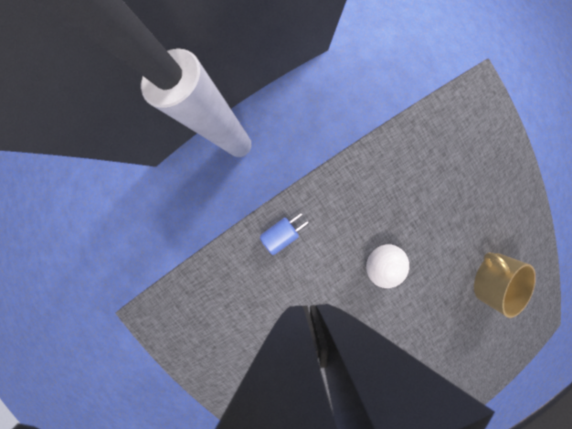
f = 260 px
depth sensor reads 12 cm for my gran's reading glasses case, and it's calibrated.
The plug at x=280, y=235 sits 31 cm from the camera.
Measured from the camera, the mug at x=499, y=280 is 29 cm away.
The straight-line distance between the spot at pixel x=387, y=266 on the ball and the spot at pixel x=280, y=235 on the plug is 14 cm.
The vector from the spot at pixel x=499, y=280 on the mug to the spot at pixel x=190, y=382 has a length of 53 cm.
